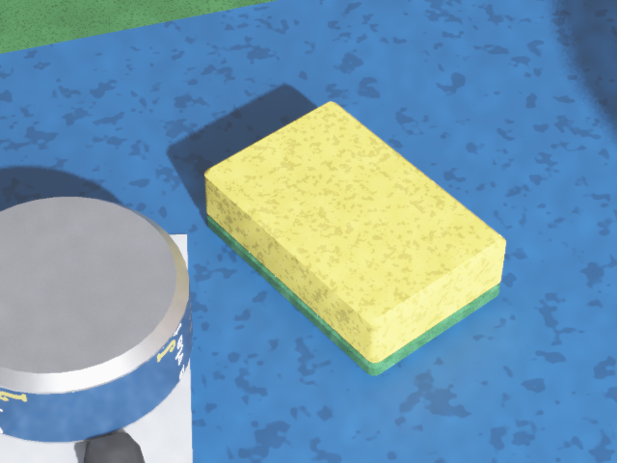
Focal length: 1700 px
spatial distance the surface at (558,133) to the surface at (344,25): 4 inches.
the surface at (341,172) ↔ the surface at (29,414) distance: 6 inches.
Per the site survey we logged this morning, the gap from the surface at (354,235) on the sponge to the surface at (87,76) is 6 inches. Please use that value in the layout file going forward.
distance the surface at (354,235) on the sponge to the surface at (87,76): 6 inches.
